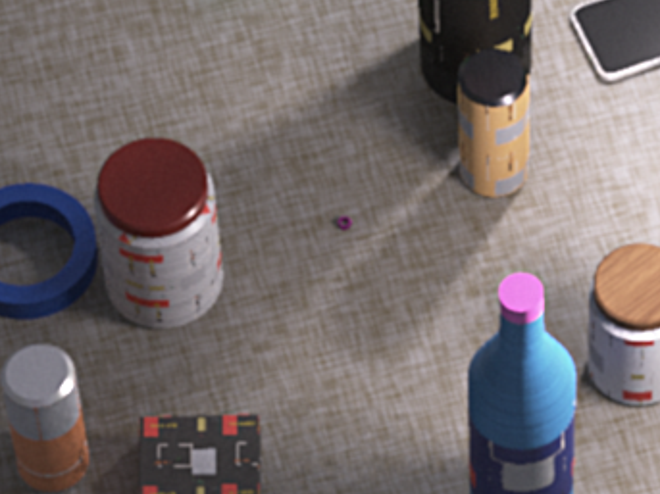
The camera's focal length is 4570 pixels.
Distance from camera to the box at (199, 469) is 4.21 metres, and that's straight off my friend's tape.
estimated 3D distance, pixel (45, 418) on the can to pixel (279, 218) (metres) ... 0.39
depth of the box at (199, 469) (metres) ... 4.21
